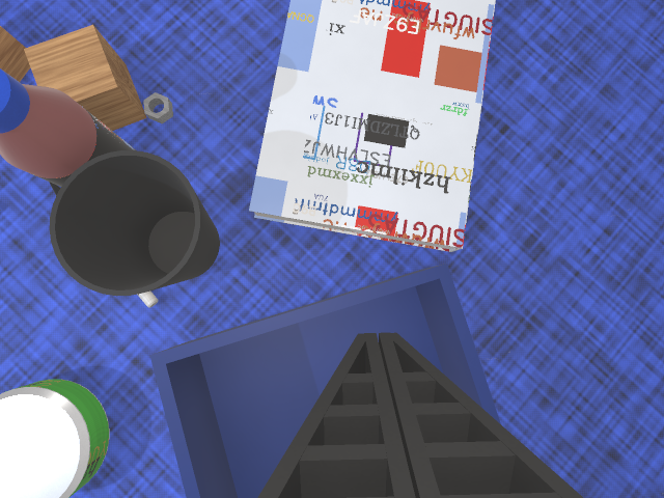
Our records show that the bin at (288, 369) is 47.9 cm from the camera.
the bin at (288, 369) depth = 47.9 cm
